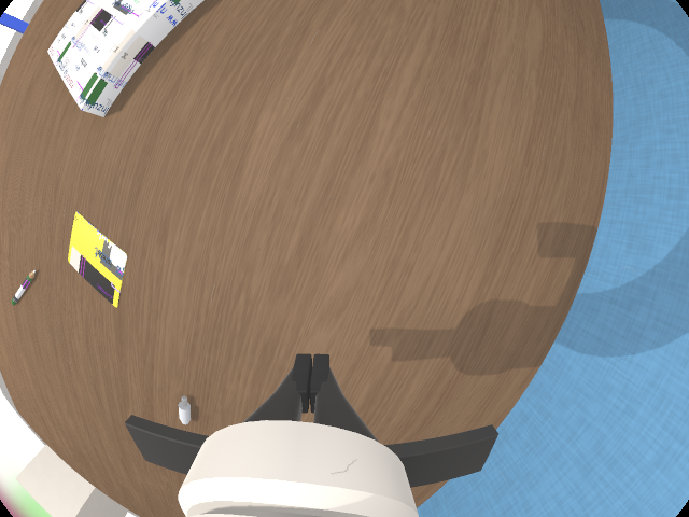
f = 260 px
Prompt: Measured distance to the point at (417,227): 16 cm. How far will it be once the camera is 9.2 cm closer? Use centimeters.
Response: 6.8 cm

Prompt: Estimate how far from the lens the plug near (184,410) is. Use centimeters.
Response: 17 cm

